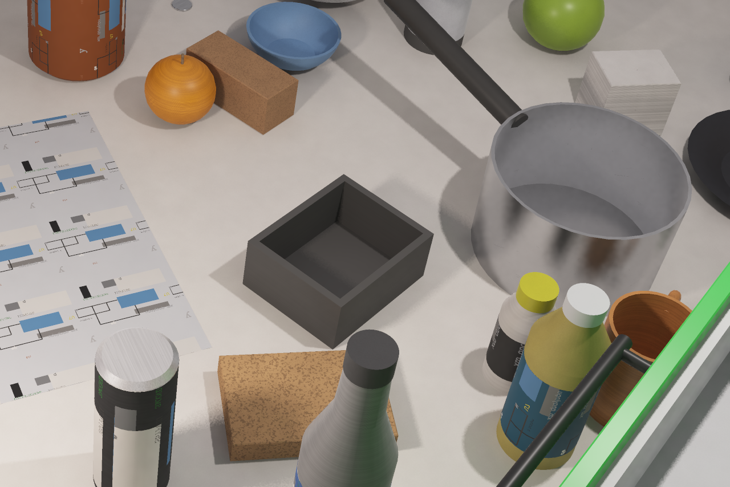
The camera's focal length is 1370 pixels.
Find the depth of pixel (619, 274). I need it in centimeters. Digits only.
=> 111.1
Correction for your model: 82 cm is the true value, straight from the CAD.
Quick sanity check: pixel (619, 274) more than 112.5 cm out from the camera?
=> No.
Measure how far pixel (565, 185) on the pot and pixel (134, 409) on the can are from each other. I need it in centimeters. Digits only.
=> 39.3
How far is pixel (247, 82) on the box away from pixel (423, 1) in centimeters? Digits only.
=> 16
